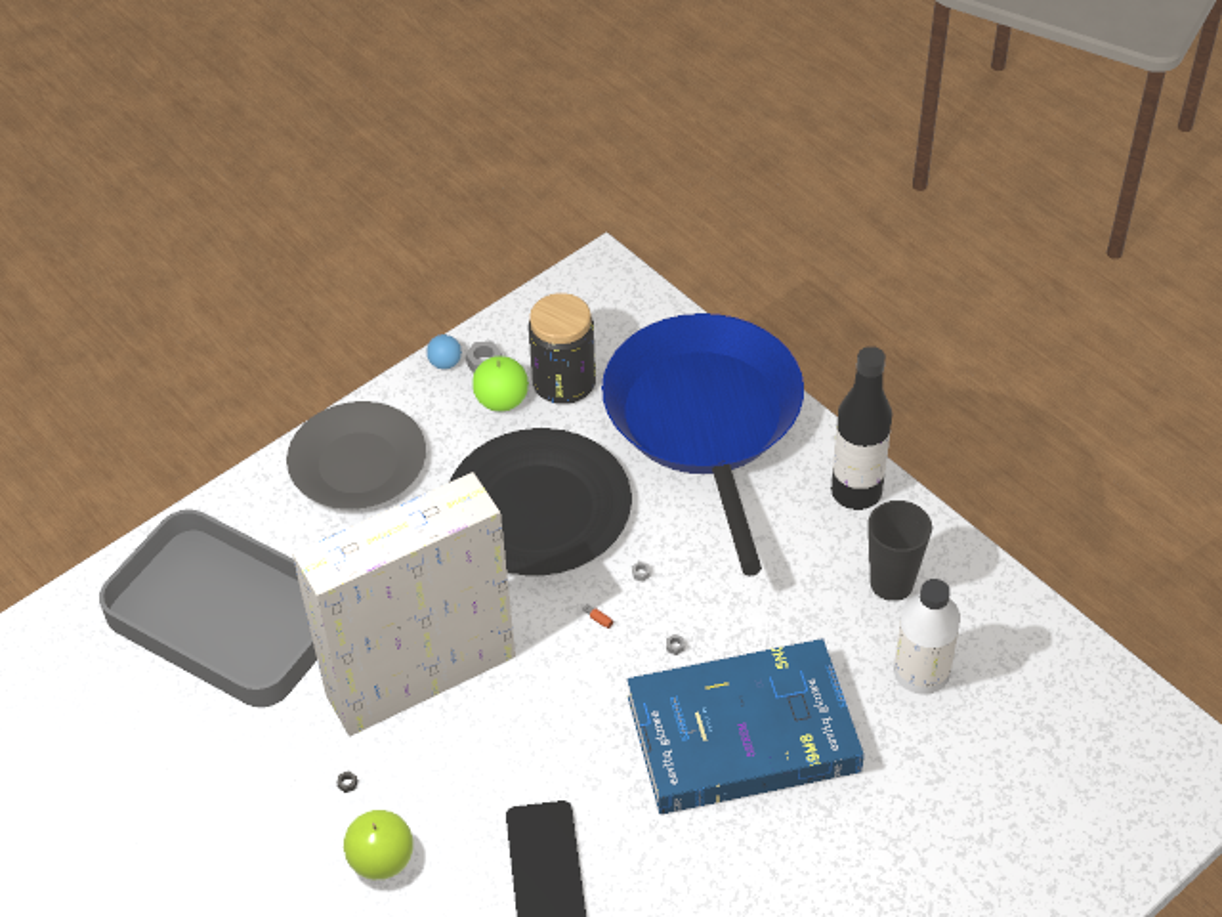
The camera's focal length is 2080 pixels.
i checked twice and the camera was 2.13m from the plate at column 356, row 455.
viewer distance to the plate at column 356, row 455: 2.13m
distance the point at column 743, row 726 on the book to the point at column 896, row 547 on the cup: 0.25m
